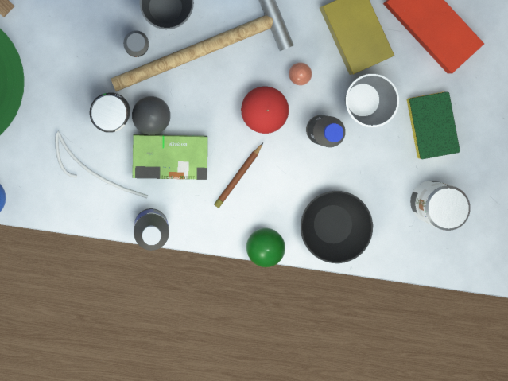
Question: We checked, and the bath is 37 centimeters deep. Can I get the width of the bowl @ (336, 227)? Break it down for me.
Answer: Distance: about 187.6 cm
Endpoints: (300, 227), (372, 227)
Size in the image = 372 - 300 = 72 px
Focal length: about 1090 px
True size = distance * size in the image / focal length = 187.6 * 72 / 1090 = 12.4 cm
